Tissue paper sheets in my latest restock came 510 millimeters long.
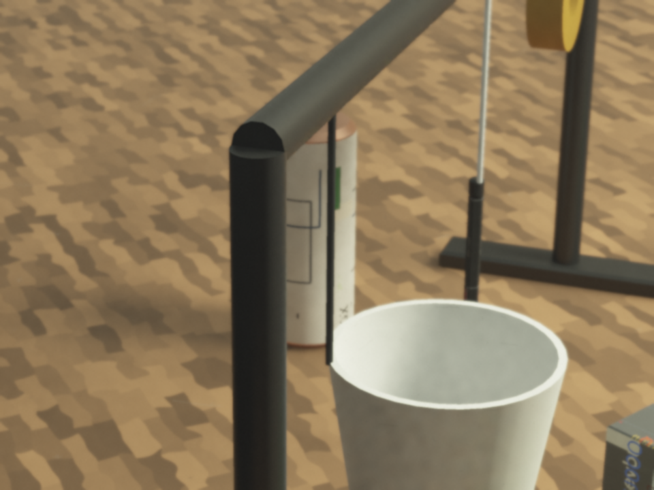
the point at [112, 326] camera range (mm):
1020
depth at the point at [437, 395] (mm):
679
